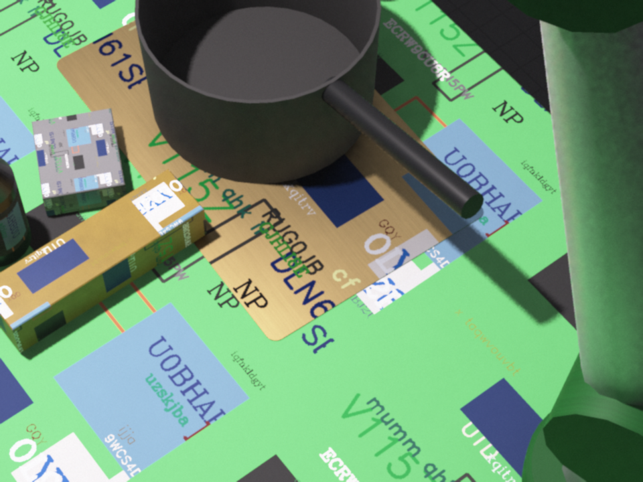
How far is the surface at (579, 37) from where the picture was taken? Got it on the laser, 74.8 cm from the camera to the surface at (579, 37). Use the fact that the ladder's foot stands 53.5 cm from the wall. 74.8 cm from the camera.
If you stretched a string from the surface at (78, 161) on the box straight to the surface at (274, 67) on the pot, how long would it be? 19.9 cm
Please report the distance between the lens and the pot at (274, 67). The camera is 139.1 cm from the pot at (274, 67).
